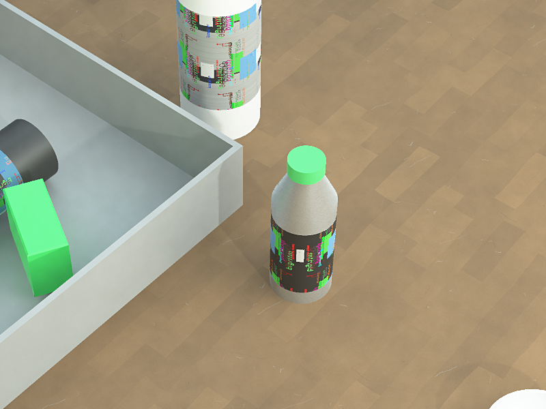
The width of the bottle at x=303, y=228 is 5.1 centimetres.
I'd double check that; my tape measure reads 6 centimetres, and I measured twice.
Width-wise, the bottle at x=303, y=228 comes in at 6 centimetres.
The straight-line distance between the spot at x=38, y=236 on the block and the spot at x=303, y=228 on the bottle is 25.6 centimetres.
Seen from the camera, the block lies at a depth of 125.7 centimetres.
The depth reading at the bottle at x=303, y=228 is 121.1 centimetres.
